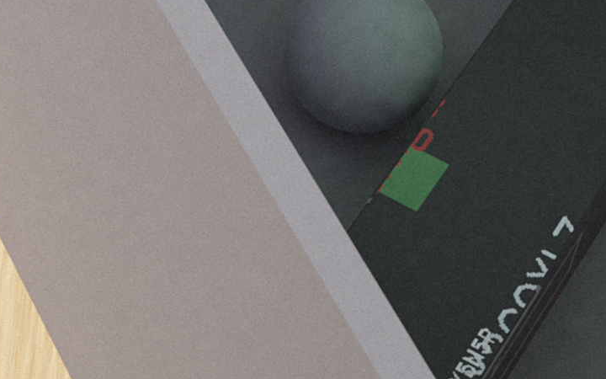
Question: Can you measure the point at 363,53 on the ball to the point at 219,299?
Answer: 6.3 inches.

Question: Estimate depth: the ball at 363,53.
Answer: 19.8 inches.

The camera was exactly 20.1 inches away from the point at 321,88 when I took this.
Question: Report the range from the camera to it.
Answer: 20.1 inches.

